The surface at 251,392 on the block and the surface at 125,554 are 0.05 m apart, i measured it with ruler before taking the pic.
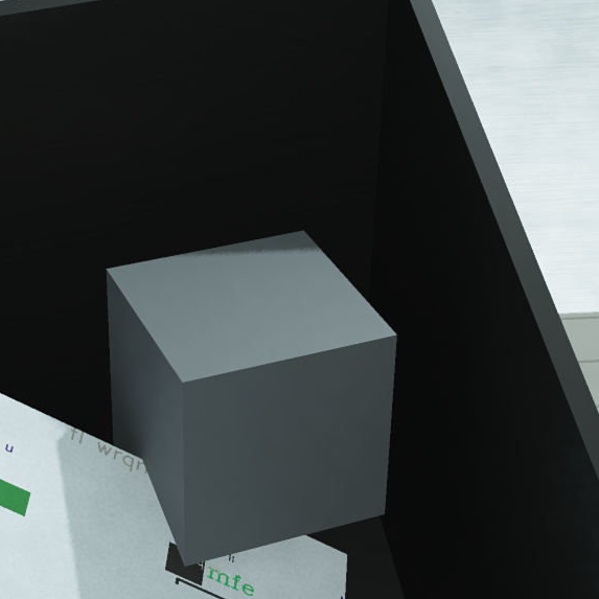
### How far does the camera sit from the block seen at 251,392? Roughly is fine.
Roughly 0.39 m

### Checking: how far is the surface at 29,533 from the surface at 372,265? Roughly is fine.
Roughly 0.19 m

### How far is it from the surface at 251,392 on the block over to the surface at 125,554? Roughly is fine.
0.05 m

